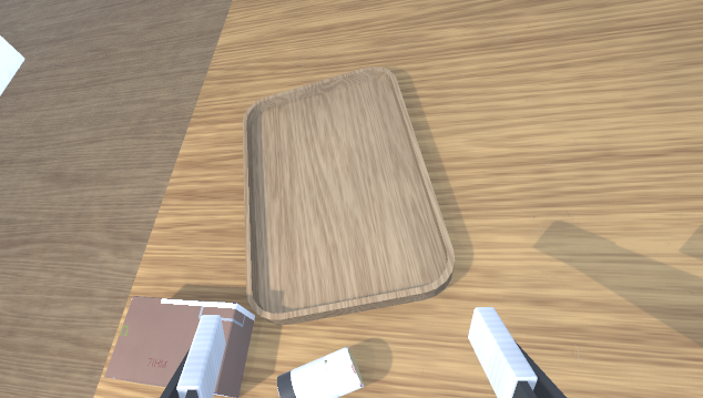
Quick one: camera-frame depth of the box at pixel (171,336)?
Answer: 248 mm
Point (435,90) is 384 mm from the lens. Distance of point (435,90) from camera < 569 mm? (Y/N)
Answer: Y
